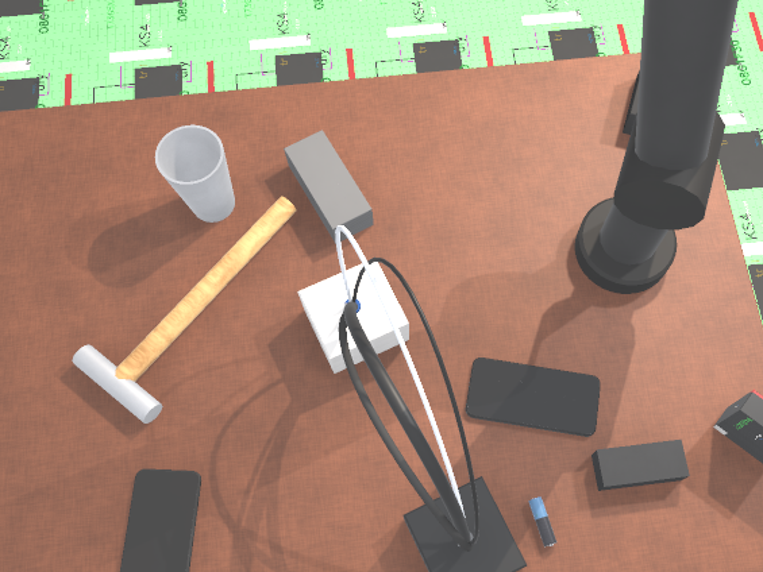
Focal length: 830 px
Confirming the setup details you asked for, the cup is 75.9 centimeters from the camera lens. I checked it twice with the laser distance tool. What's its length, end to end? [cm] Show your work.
Depth: about 75.9 cm (from the question)
Opposite edges: (170, 132), (233, 207)
Span in the image = sqrt((233 - 170)^2 + (207 - 132)^2) = 98 px
True span = depth * span in the image / focal length = 75.9 * 98 / 830 = 9.0 cm
